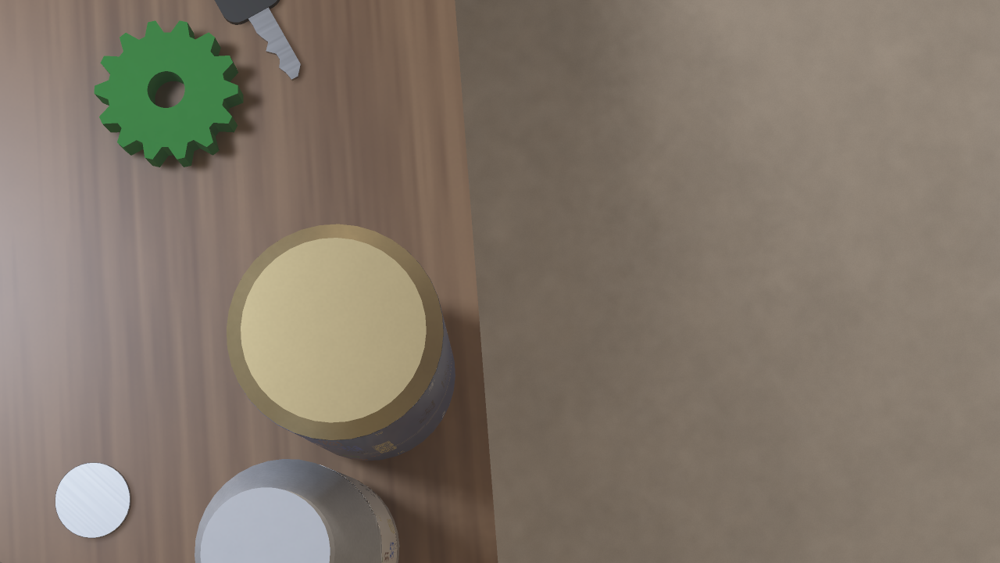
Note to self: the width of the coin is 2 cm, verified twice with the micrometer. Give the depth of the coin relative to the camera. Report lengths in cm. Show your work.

True span = 2.0 cm (as stated)
Edge pixels: (55, 500), (130, 500)
Span in pixels = 130 - 55 = 75 px
Focal length ≈ 1940 px
Distance from the camera = focal length * true span / span in pixels = 1940 * 2.0 / 75 = 51.7 cm
